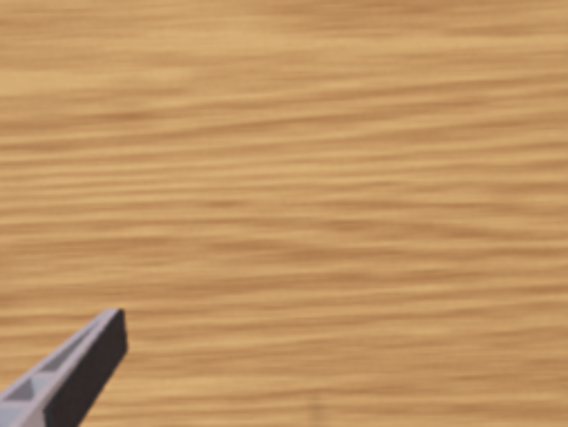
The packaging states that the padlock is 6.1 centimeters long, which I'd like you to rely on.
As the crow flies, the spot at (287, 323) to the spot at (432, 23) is 15 centimeters.
